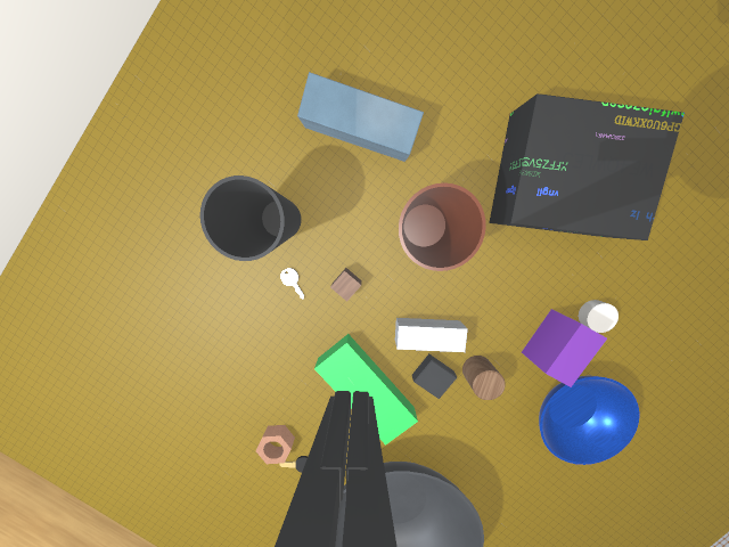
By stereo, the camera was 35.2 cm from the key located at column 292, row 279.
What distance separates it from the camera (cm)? Depth: 35.2 cm.
